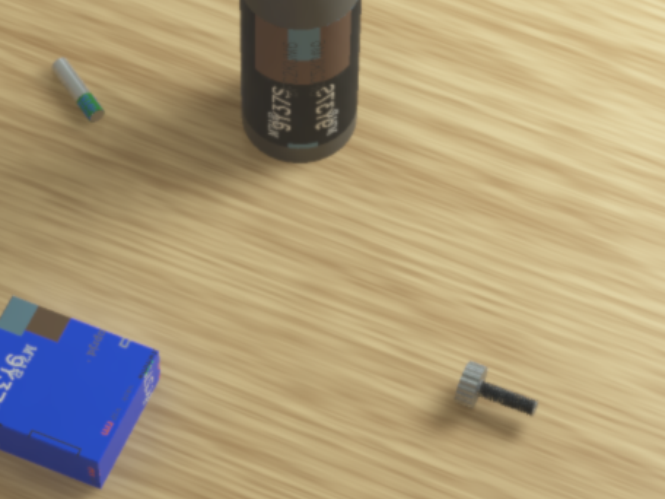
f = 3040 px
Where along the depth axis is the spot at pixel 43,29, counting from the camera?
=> 5.8 feet
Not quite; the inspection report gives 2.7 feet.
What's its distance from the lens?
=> 2.7 feet
